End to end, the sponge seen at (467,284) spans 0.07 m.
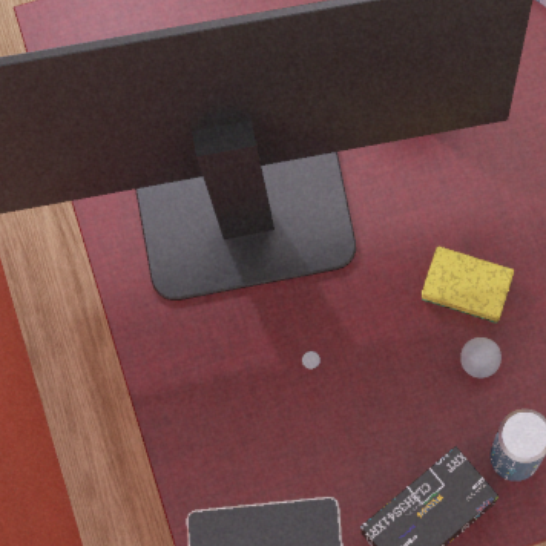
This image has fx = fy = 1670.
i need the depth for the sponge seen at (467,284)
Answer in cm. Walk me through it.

Physical span: about 7.0 cm (your figure)
Opposite edges: (428, 272), (505, 296)
Span in the image = sqrt((505 - 428)^2 + (296 - 272)^2) = 81 px
Distance from the camera = focal length * physical span / span in the image = 1670 * 7.0 / 81 = 144.3 cm
